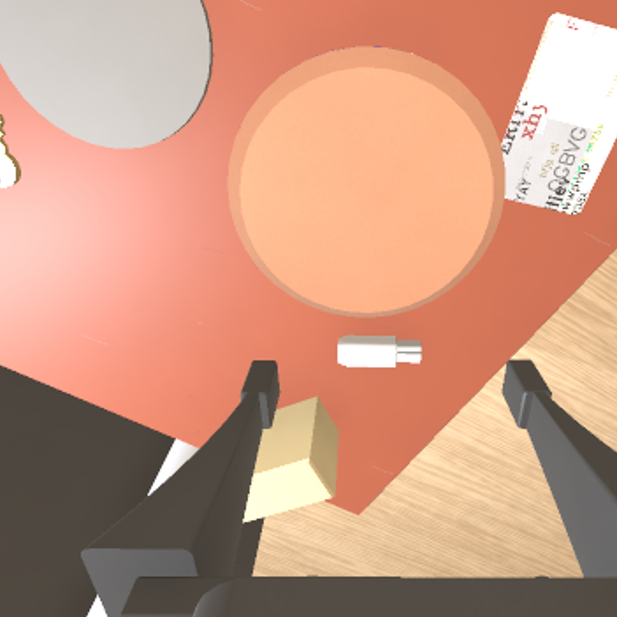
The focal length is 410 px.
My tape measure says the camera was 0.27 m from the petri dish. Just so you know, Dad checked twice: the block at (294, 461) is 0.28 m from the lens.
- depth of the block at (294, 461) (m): 0.28
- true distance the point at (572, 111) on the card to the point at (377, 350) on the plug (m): 0.18
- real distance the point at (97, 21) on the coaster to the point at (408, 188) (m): 0.2
